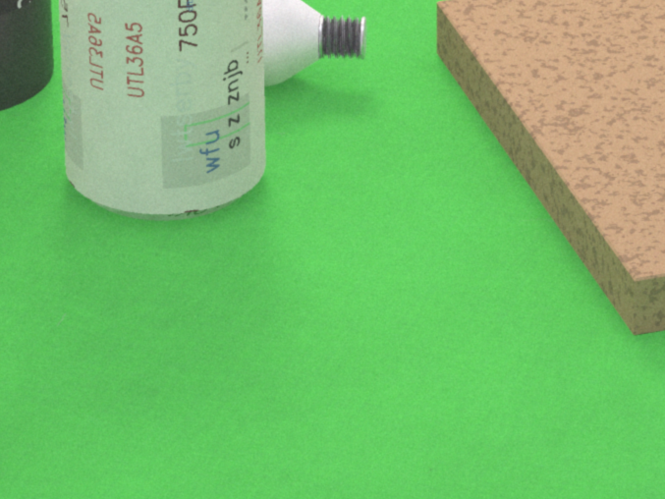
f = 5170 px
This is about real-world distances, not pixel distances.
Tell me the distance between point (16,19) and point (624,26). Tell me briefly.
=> Estimated: 23 centimeters.
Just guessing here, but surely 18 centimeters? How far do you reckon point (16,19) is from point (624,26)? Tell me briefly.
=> Straight line: 23 centimeters.
